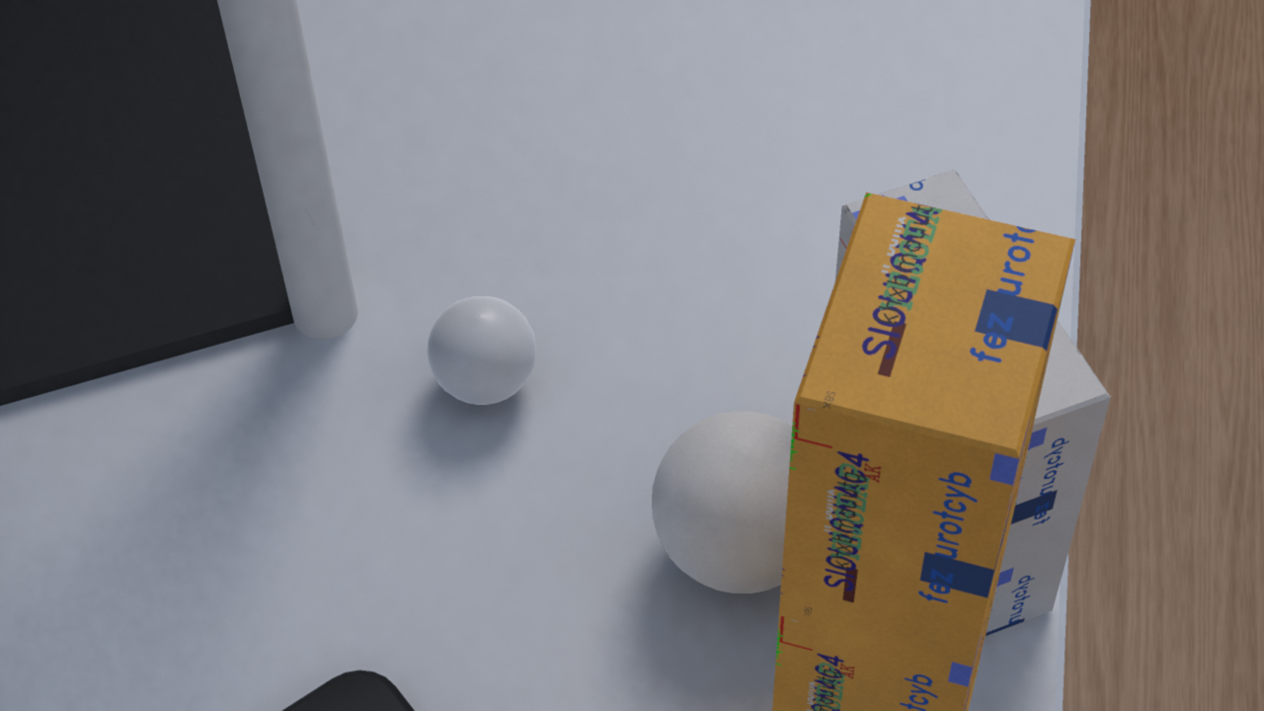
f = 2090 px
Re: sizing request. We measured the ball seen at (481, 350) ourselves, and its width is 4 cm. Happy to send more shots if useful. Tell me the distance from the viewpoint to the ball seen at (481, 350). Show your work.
Physical size = 4.0 cm (given)
Edge pixels: (428, 350), (535, 350)
Apparent size = 535 − 428 = 107 px
Distance = focal length × physical size / apparent size = 2090 × 4.0 / 107 = 78.1 cm
